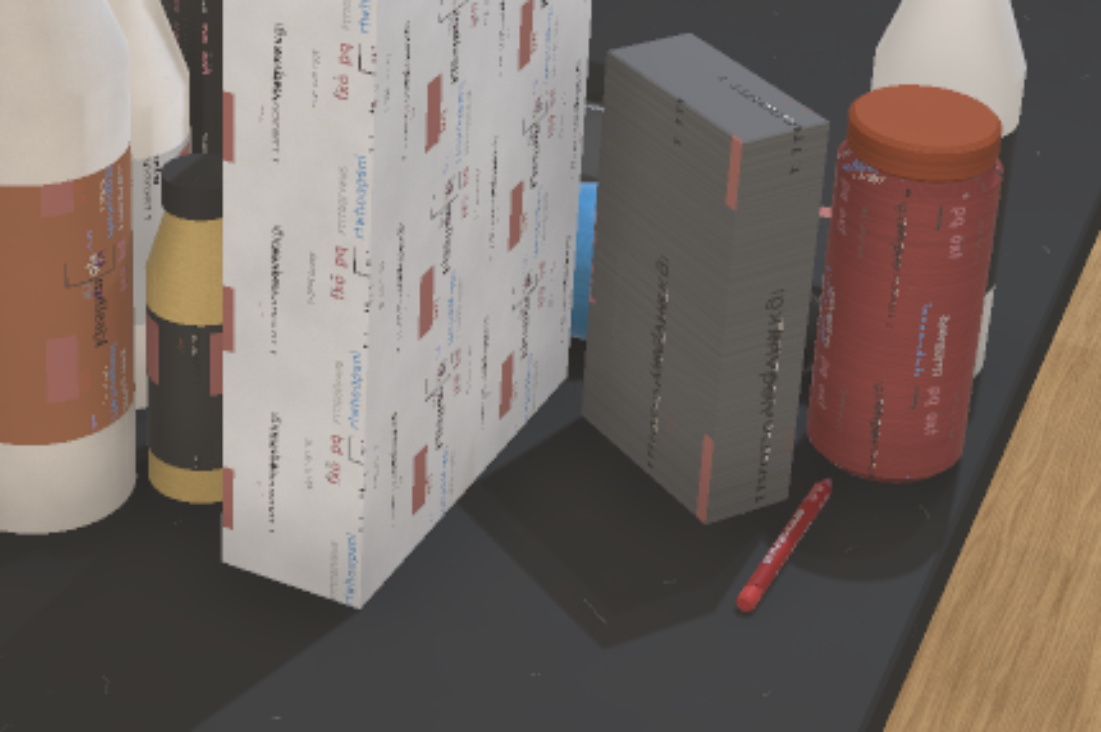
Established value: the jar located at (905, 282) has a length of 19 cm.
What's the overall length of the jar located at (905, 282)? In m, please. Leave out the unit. 0.19
